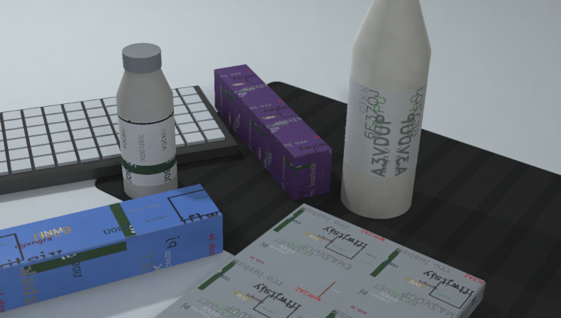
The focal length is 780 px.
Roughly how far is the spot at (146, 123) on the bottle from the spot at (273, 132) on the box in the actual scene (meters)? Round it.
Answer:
0.11 m
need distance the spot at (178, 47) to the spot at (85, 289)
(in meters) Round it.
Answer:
0.45 m
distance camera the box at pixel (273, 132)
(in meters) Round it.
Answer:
0.67 m
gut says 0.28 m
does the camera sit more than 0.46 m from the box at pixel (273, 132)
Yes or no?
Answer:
yes
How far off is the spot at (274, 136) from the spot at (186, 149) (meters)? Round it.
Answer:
0.09 m
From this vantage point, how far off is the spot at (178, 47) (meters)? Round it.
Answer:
0.94 m
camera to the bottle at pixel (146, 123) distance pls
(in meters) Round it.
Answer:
0.62 m
